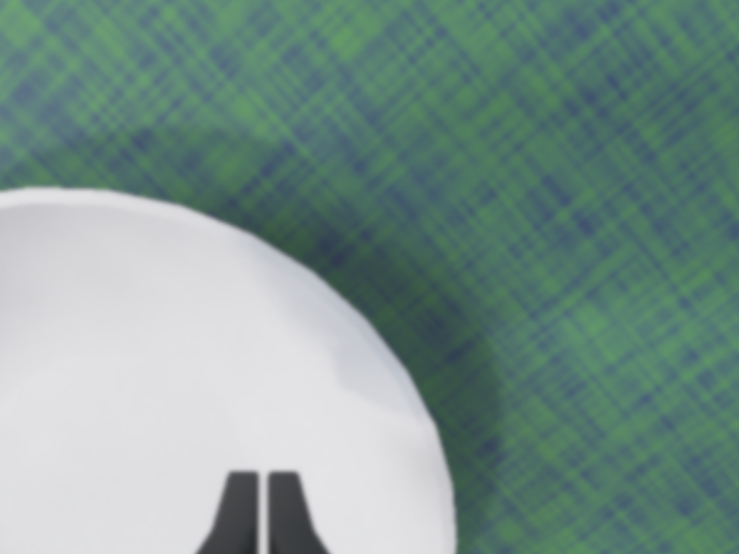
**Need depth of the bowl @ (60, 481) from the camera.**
21.8 cm.

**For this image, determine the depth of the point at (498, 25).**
20.2 cm.

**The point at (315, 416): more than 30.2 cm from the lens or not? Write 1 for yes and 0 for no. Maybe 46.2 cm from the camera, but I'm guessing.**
0

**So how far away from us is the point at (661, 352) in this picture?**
23.3 cm.

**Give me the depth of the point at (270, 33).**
19.5 cm.

